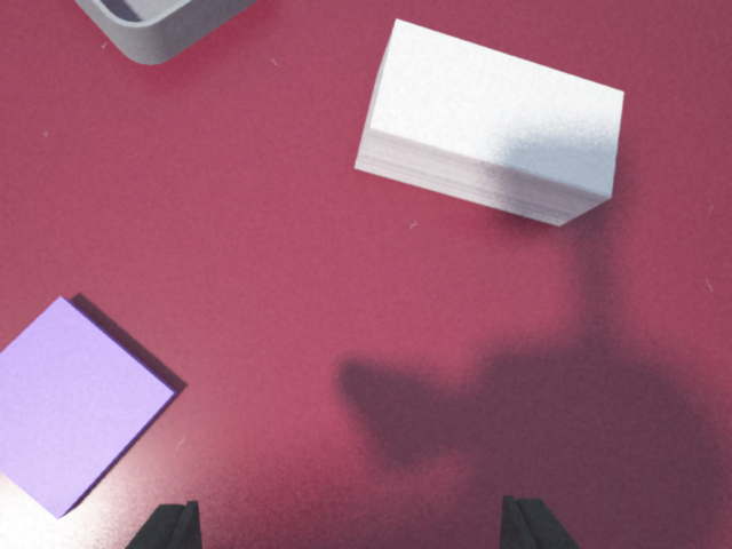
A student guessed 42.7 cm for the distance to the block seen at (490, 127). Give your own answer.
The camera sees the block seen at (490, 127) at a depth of 22.1 cm.
